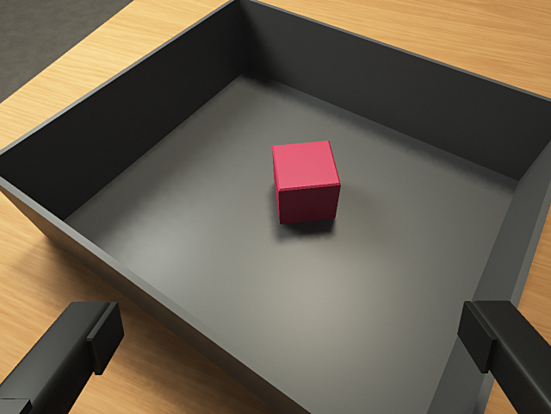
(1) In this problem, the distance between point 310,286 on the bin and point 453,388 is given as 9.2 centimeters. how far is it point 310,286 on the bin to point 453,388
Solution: 9.2 centimeters
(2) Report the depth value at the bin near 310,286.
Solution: 22.8 centimeters
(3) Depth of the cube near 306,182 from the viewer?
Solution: 22.7 centimeters
